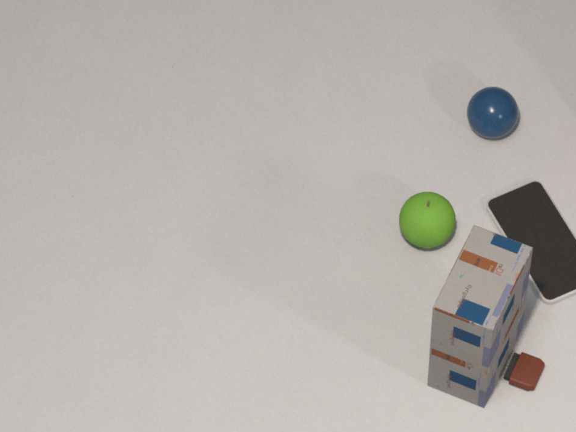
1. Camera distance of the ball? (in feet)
9.9
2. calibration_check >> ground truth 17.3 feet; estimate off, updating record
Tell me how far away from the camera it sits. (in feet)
17.3
